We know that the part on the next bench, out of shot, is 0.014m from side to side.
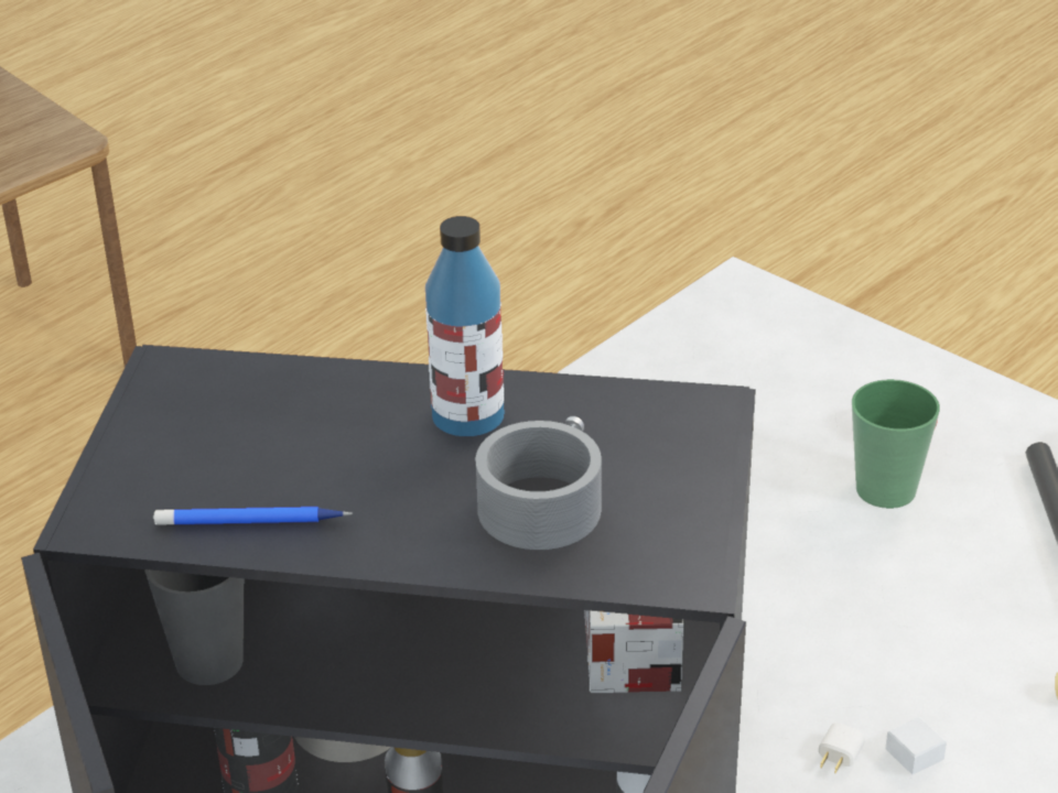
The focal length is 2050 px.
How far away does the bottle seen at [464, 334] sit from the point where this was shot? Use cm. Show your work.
Real size ~ 5.7 cm
Edge pixels: (426, 327), (501, 324)
Apparent size = sqrt((501 - 426)**2 + (327 - 324)**2) = 75 px
Distance from the camera = focal length * real size / apparent size = 2050 * 5.7 / 75 = 155.8 cm
